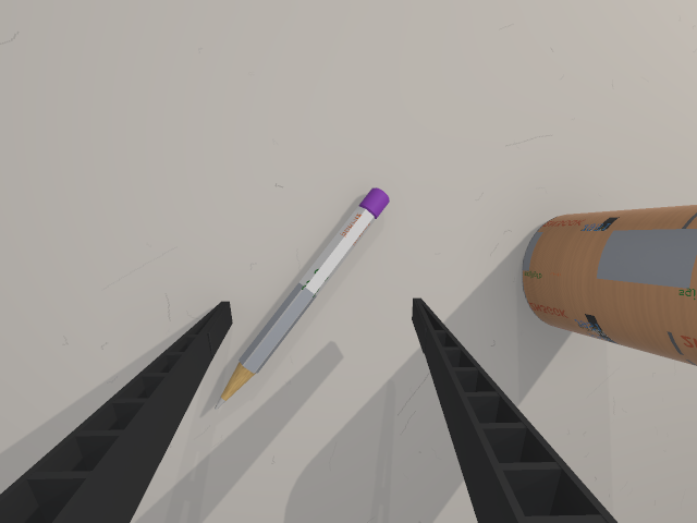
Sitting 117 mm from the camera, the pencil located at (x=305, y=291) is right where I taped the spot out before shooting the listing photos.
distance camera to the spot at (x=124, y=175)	106 mm
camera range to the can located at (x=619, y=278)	110 mm
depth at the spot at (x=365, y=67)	126 mm
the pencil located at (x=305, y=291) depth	117 mm
